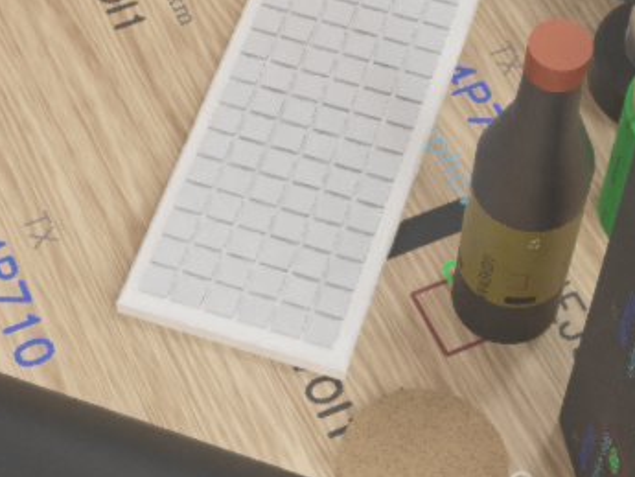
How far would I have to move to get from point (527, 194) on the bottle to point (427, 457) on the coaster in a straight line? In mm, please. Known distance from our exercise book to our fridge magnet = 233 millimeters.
164 millimeters
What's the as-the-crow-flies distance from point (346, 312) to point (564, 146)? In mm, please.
185 millimeters
